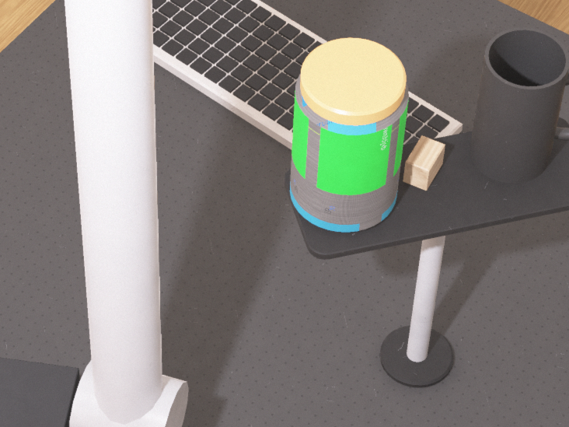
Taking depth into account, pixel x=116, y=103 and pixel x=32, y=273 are 2.1 feet apart.
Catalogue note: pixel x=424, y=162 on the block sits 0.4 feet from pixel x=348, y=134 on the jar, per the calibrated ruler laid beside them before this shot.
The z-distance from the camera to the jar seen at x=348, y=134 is 4.7 feet.
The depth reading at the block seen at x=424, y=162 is 5.1 feet.
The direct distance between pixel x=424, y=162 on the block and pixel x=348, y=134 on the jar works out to 0.4 feet.
